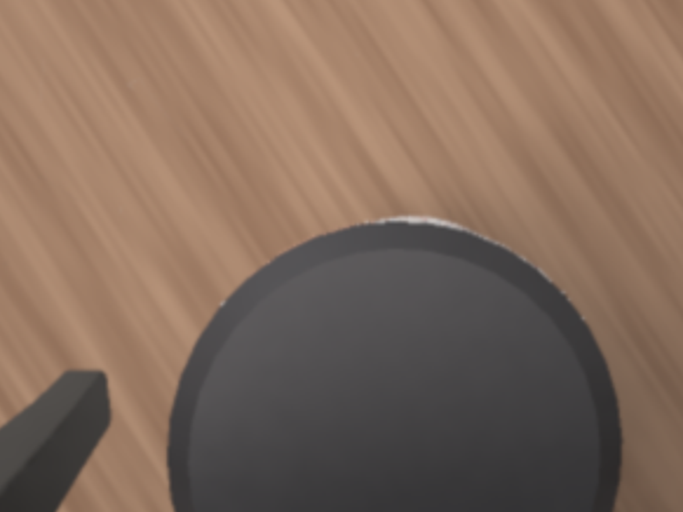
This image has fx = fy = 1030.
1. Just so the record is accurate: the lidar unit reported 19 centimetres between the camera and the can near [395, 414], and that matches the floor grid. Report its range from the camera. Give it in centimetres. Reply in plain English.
The can near [395, 414] sits 19 centimetres from the camera.
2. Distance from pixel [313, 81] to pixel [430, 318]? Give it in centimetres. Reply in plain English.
The straight-line distance between pixel [430, 318] and pixel [313, 81] is 17.3 centimetres.
